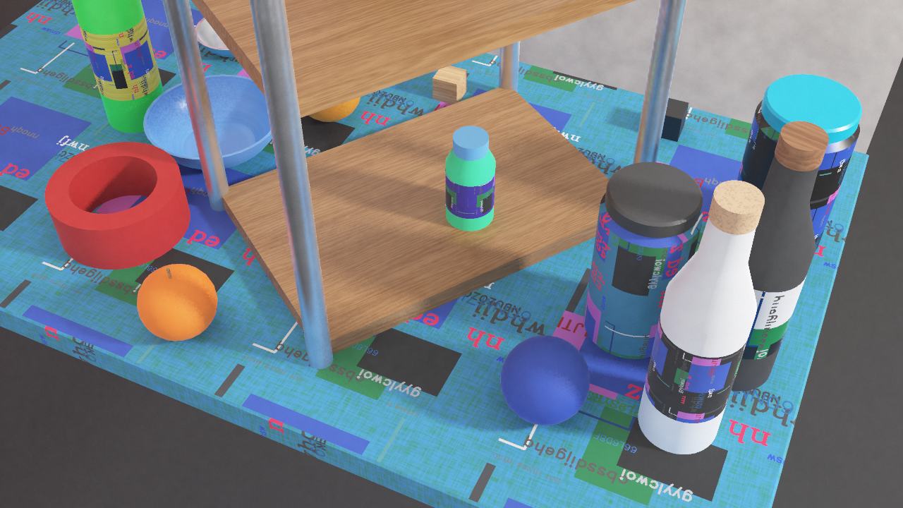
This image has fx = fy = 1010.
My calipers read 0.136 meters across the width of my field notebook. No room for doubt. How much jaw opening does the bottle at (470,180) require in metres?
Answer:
0.042 meters
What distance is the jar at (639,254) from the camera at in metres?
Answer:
0.722 meters
